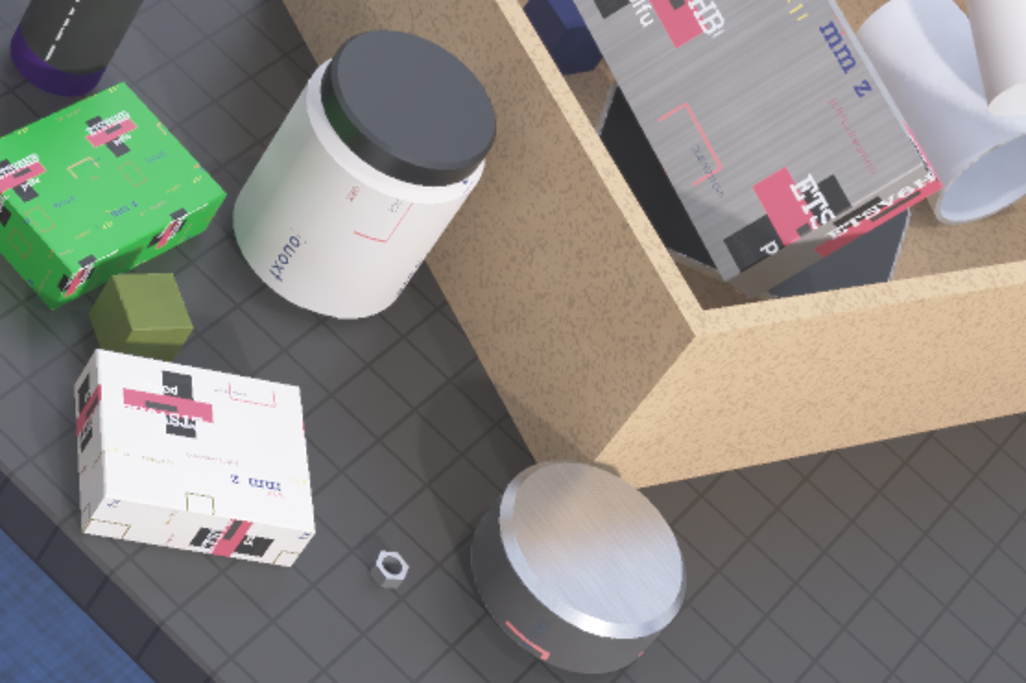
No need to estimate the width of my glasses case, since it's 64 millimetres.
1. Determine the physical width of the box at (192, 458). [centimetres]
around 9.3 centimetres
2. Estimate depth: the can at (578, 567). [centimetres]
around 122.3 centimetres
